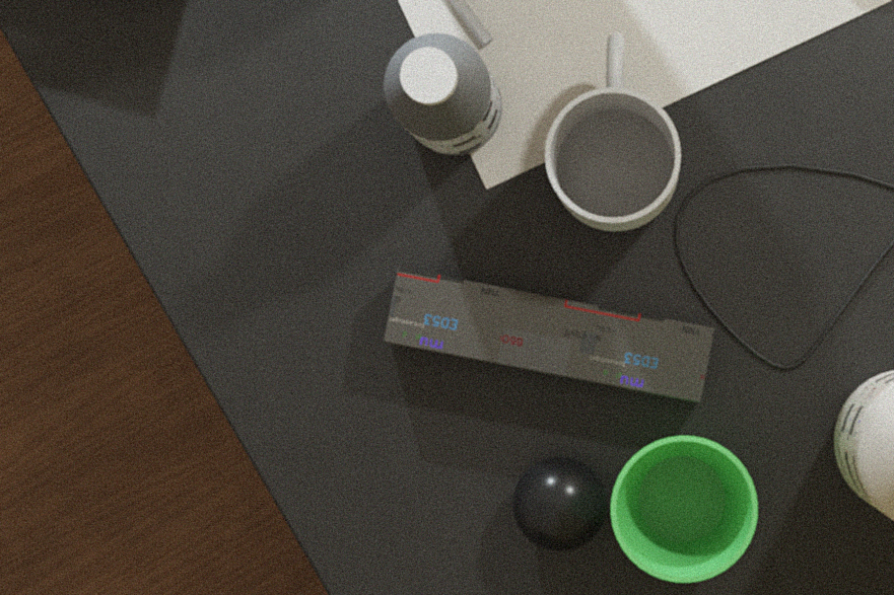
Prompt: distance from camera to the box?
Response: around 1.52m

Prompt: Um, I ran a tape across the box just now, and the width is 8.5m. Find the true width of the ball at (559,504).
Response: around 0.06m

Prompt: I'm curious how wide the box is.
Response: That 8.5m doesn't fit this picture. I'd estimate 0.04m.

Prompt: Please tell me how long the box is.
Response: around 0.19m

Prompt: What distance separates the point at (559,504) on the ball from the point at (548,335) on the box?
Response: around 0.1m

